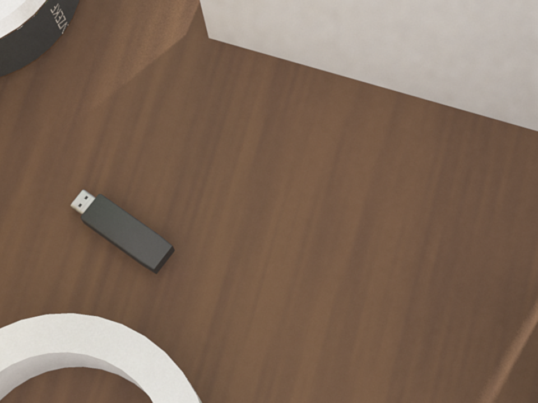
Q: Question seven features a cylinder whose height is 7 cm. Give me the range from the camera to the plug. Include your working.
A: Actual span: about 1.3 cm
Edges: (111, 243), (131, 215)
Span in the image = sqrt((131 - 111)^2 + (243 - 215)^2) = 34 px
Focal length: about 1140 px
Distance = focal length * actual span / span in the image = 1140 * 1.3 / 34 = 43.6 cm
